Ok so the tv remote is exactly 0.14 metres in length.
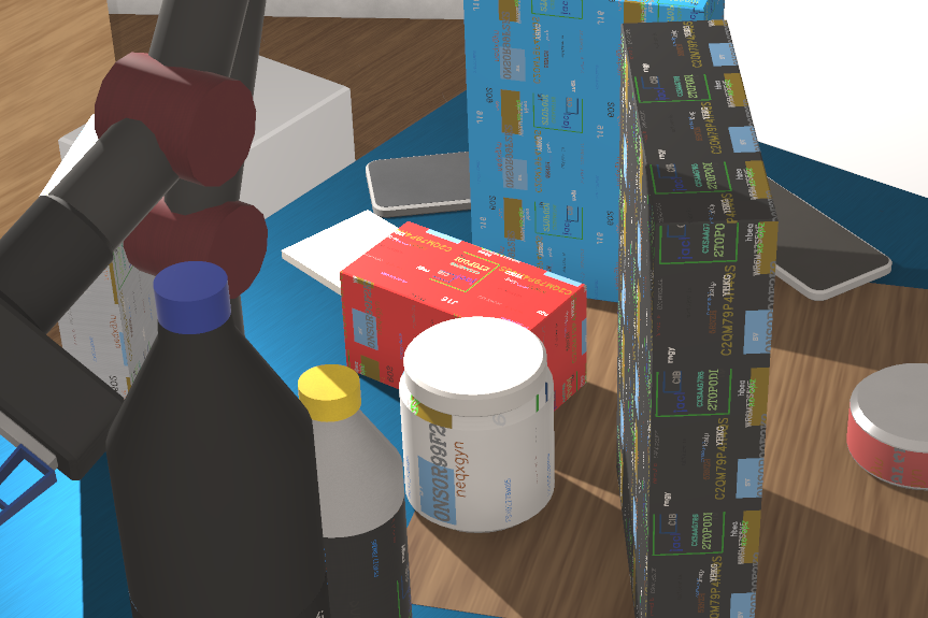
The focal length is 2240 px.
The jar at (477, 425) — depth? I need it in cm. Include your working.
Actual size ≈ 12.0 cm
Opposite edges: (475, 317), (478, 532)
Size in the image = √((478 - 475)² + (532 - 317)²) = 215 px
Distance = focal length · actual size / size in the image = 2240 · 12.0 / 215 = 125.0 cm
